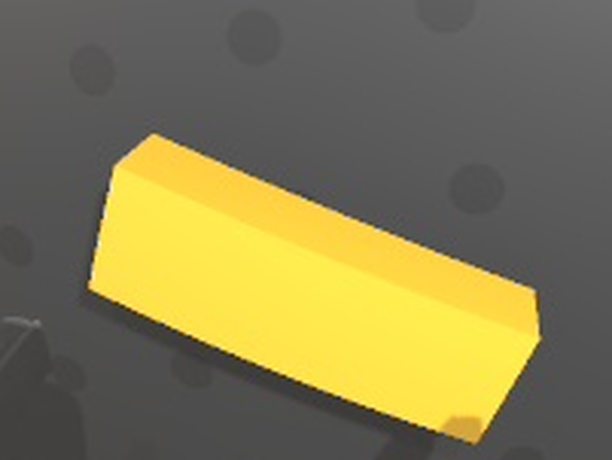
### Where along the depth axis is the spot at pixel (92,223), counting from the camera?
That's 17.7 cm.

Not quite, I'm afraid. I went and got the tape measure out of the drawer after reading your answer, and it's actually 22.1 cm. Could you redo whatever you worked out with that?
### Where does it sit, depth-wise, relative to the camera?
22.1 cm from the camera.

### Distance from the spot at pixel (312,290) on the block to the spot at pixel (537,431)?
Straight line: 9.2 cm.

